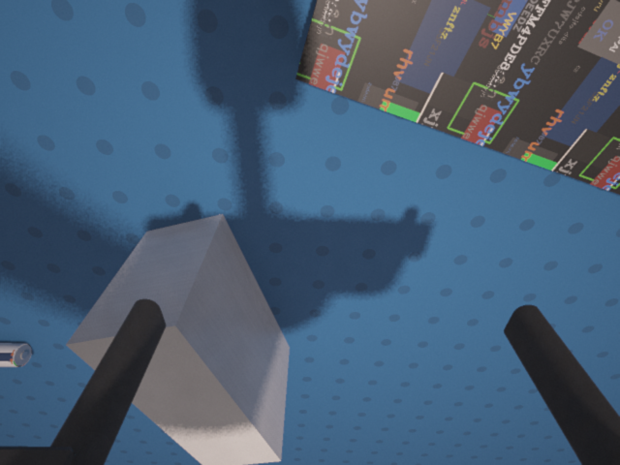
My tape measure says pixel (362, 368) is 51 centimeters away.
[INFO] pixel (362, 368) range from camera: 51 centimeters
